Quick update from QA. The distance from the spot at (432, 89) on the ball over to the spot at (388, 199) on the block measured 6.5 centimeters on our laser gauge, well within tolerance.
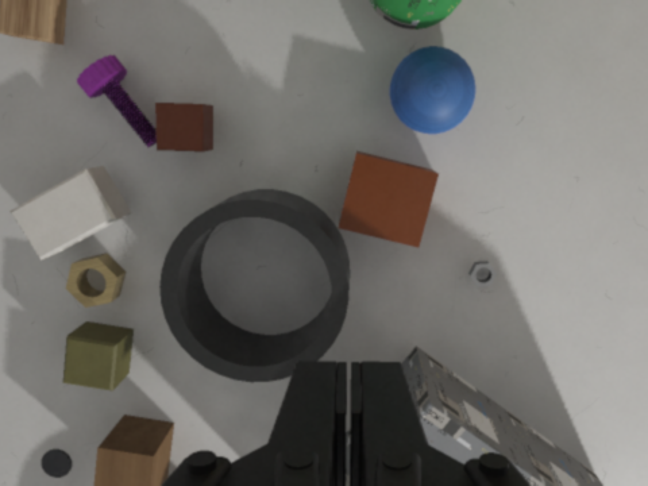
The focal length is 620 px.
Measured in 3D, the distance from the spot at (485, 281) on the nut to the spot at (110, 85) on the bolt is 25 centimeters.
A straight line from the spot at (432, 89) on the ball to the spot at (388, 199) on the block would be 6.5 centimeters long.
